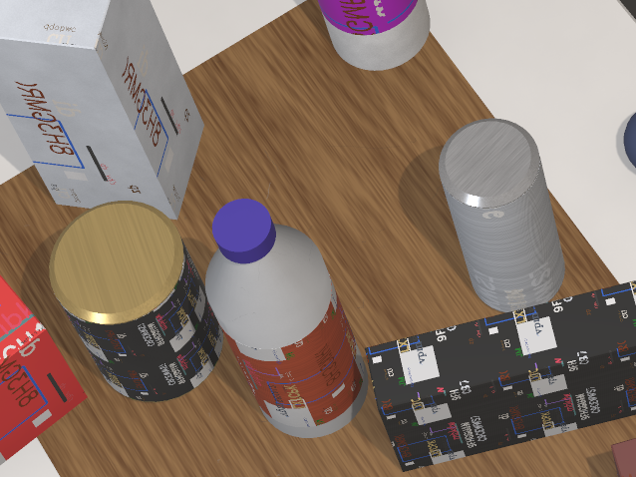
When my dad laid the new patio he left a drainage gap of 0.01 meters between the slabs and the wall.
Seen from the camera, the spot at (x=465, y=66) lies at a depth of 1.66 meters.
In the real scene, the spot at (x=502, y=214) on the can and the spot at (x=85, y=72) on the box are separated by 0.23 meters, point to point.
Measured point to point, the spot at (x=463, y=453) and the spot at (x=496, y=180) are 0.16 meters apart.
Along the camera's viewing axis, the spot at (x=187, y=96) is 1.63 meters out.
